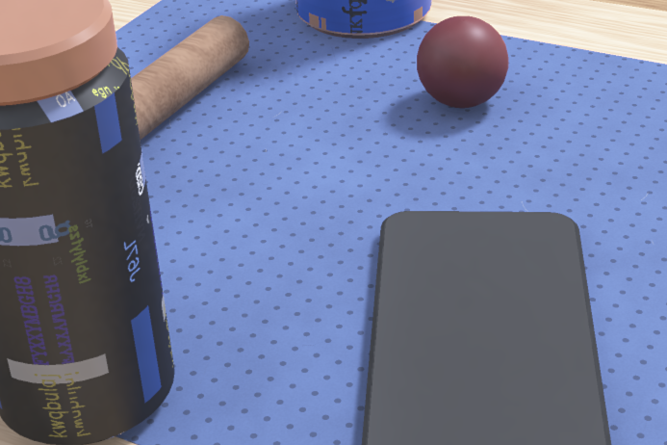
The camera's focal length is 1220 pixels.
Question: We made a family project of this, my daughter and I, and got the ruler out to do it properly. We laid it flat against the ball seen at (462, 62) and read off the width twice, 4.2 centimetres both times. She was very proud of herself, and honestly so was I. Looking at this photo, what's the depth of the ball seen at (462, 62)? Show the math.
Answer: Physical span ≈ 4.2 cm (given)
Opposite edges: (417, 61), (508, 61)
Apparent span = 508 − 417 = 91 px
Depth = focal length × physical span ÷ apparent span = 1220 × 4.2 ÷ 91 = 56.3 cm
